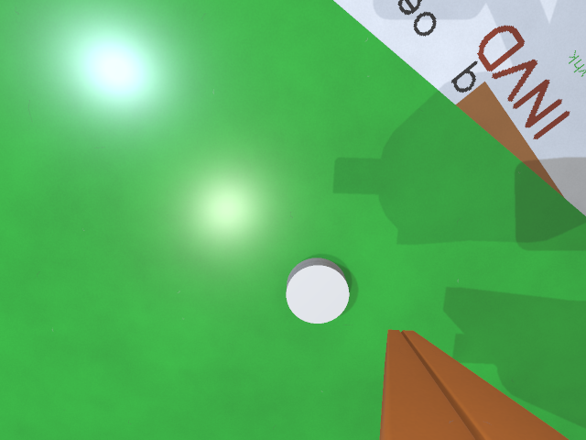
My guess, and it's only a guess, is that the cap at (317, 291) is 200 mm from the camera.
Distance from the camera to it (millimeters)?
196 mm
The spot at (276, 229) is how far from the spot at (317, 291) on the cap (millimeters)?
38 mm
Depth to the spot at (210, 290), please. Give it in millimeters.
209 mm
